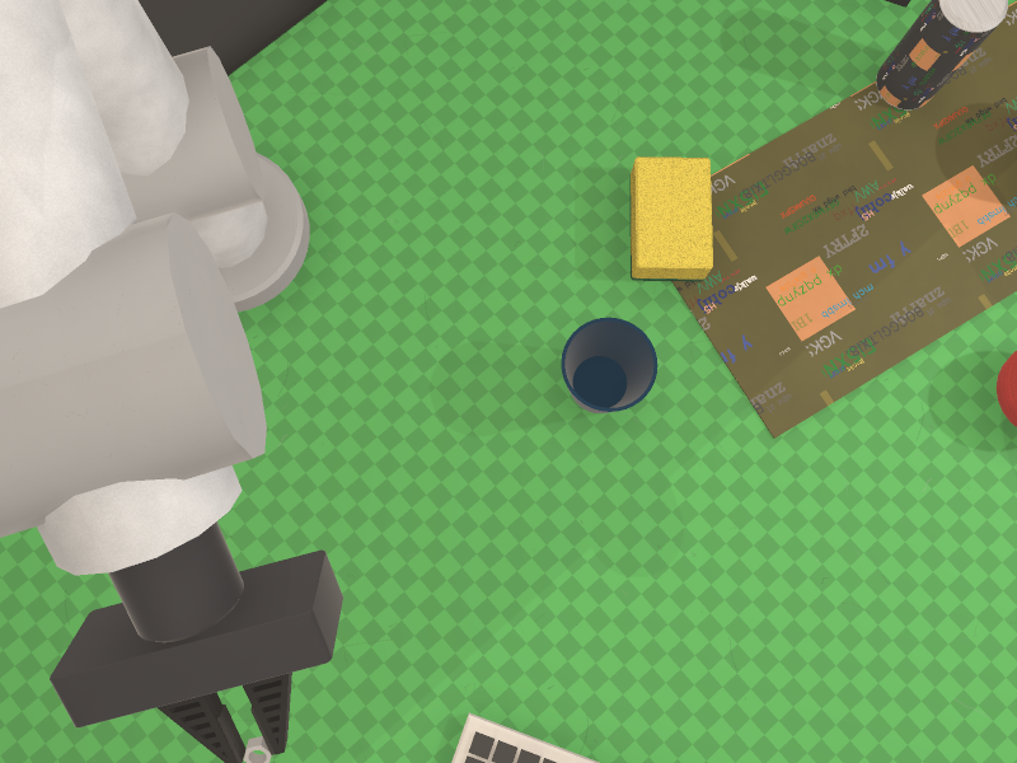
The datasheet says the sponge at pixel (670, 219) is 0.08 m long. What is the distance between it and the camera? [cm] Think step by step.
Physical span: about 8.0 cm (as stated)
Opposite edges: (671, 158), (671, 280)
Span in pixels = 280 - 158 = 122 px
Focal length: about 940 px
Distance = focal length * physical span / span in pixels = 940 * 8.0 / 122 = 61.6 cm
